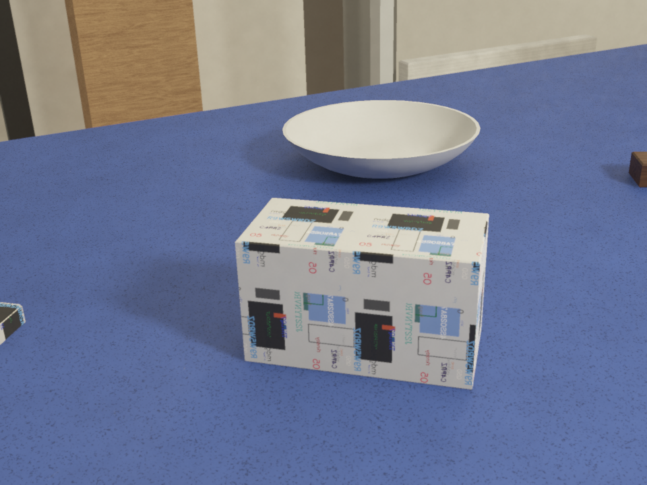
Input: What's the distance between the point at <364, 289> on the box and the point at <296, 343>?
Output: 5.4 centimeters.
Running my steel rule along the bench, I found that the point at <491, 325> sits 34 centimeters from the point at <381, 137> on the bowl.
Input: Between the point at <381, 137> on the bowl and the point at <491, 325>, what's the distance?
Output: 34 centimeters.
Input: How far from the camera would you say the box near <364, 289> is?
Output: 39.1 centimeters.
